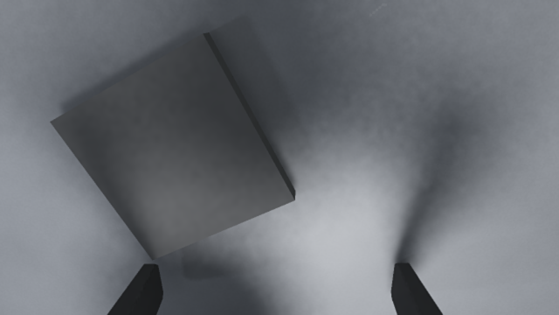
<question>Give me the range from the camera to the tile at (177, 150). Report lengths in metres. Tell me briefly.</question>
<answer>Its depth is about 0.12 meters.</answer>
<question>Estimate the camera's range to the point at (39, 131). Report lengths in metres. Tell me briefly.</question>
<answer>About 0.129 meters from the camera.</answer>
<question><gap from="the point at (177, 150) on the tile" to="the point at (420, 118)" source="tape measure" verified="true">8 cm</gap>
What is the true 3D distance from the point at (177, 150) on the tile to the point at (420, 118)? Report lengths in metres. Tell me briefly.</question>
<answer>Straight line: 0.08 meters.</answer>
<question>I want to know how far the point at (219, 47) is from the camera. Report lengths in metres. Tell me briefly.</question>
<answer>Depth: 0.114 meters.</answer>
